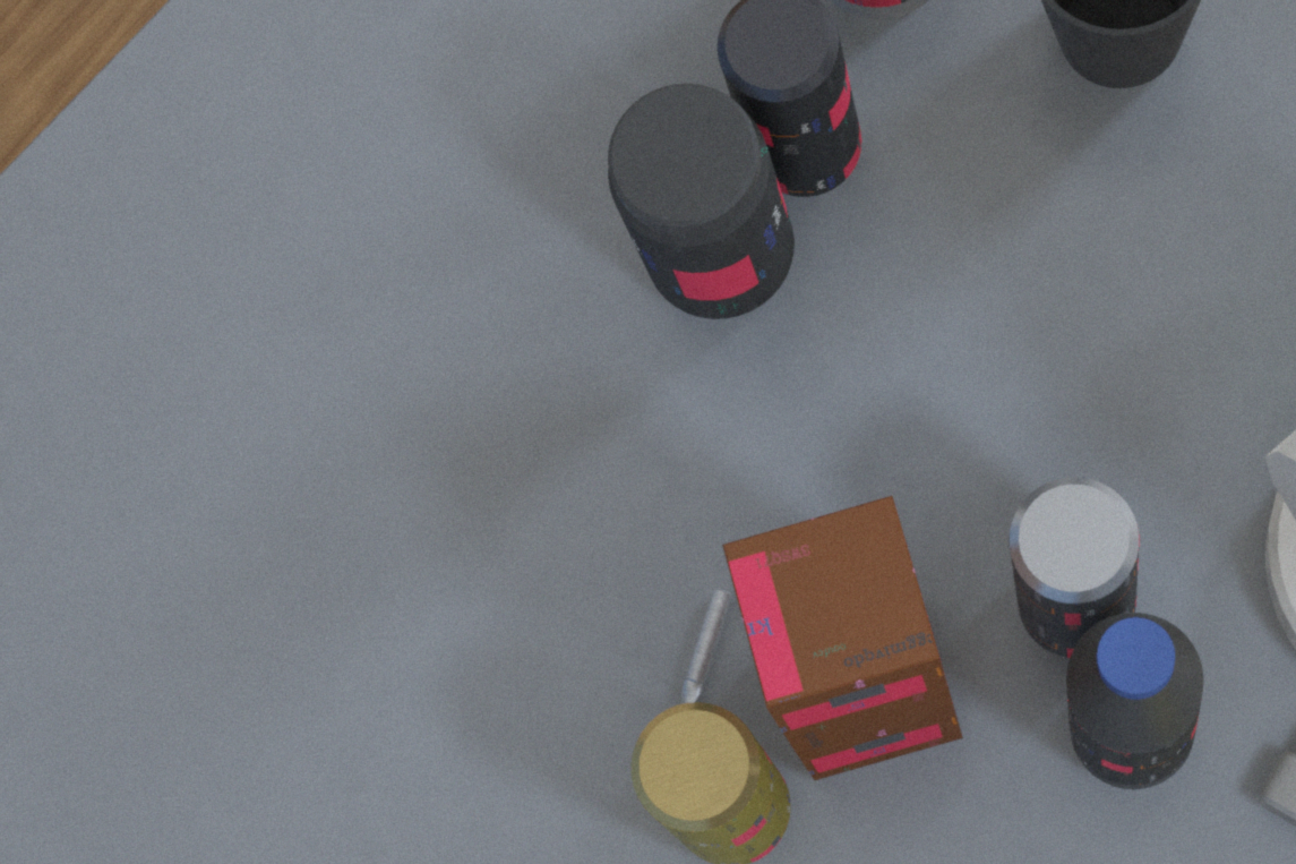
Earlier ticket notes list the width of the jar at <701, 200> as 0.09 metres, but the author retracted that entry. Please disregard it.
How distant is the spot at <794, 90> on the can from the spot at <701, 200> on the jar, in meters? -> In the real scene, the spot at <701, 200> on the jar and the spot at <794, 90> on the can are separated by 0.06 metres, point to point.
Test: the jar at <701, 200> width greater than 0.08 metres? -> No.
